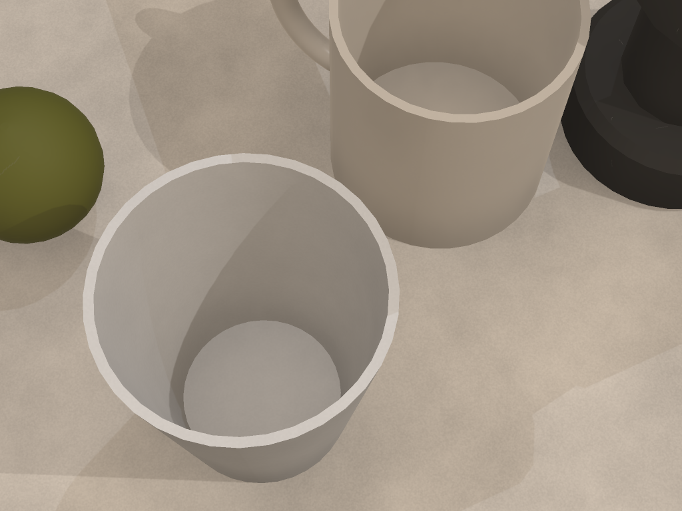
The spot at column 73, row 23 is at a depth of 48.7 centimeters.
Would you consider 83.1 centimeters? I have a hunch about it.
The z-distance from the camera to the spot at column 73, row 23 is 48.7 centimeters.
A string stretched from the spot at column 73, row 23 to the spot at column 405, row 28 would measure 14 centimeters.
